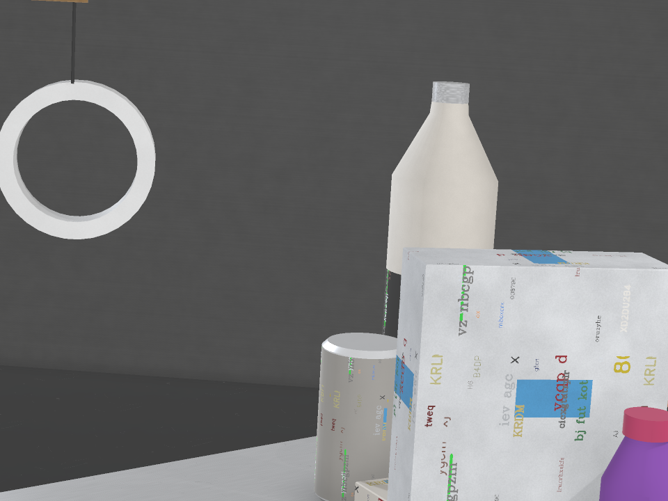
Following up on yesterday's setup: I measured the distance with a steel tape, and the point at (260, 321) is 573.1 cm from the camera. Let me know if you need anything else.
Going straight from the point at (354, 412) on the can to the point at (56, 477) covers 324.8 cm.
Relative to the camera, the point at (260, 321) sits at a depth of 573.1 cm.
